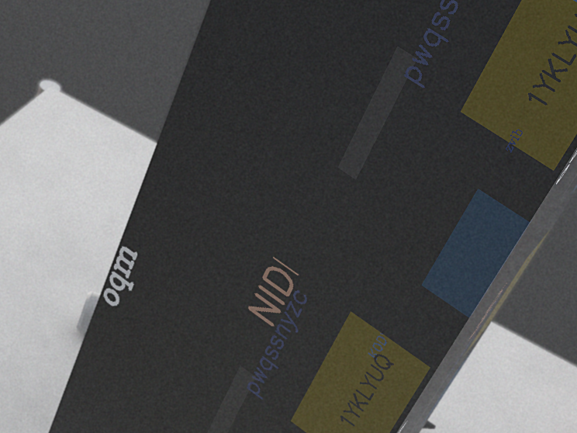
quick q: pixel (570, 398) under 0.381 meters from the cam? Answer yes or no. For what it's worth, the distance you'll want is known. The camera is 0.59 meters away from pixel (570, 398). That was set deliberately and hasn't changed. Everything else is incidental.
no
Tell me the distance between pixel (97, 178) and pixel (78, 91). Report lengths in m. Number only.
3.618
